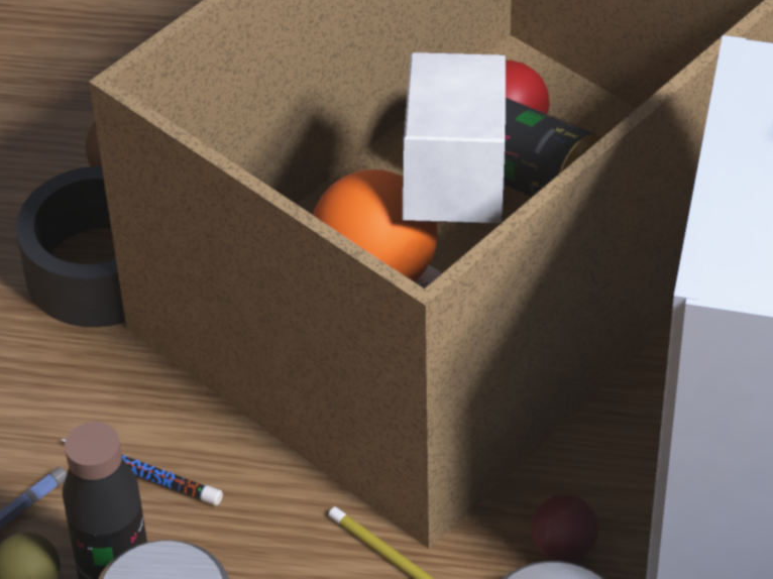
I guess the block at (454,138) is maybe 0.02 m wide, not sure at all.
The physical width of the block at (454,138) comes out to 0.06 m.
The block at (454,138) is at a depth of 1.37 m.
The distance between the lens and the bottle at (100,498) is 1.33 m.
